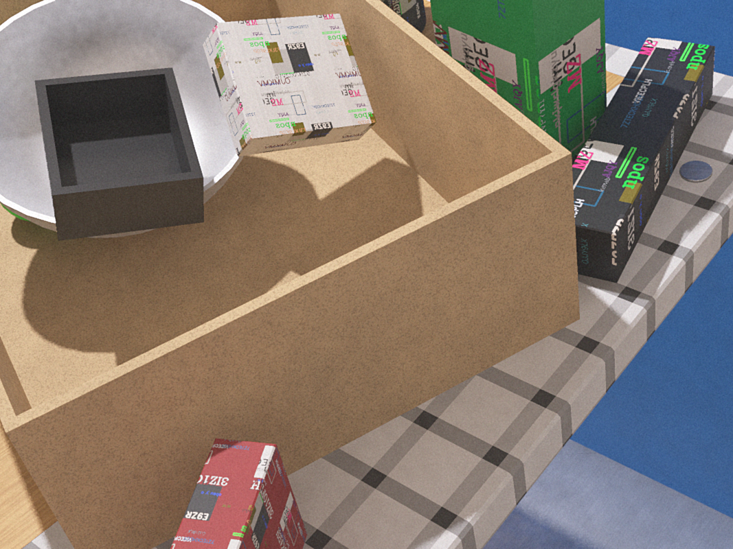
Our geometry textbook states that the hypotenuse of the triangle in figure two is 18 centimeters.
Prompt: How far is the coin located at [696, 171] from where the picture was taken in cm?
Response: 73.7 centimeters

